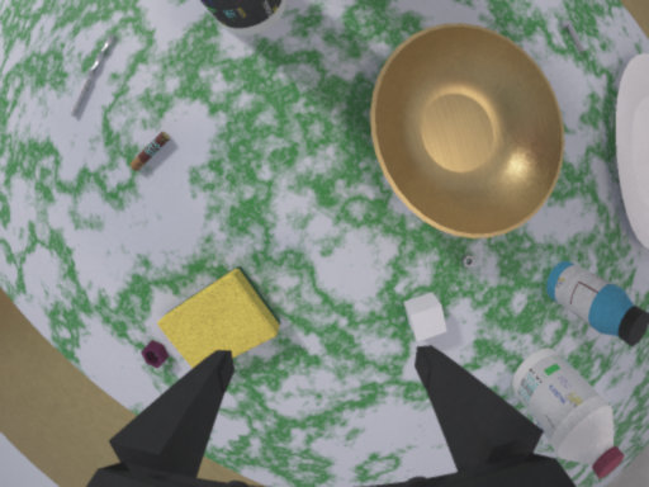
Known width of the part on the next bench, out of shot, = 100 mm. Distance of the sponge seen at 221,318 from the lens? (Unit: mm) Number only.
250
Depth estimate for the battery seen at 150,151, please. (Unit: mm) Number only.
231
